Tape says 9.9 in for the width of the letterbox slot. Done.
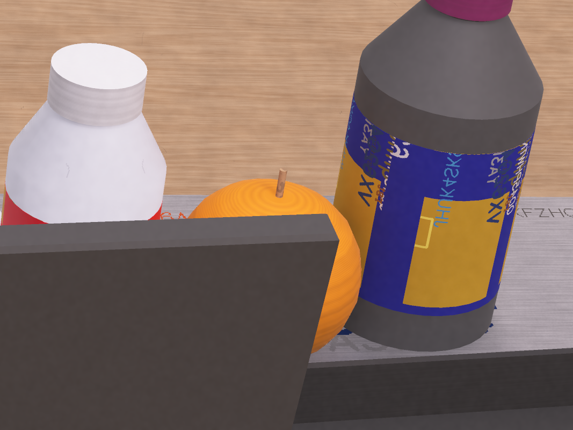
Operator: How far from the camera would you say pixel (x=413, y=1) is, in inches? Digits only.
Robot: 129
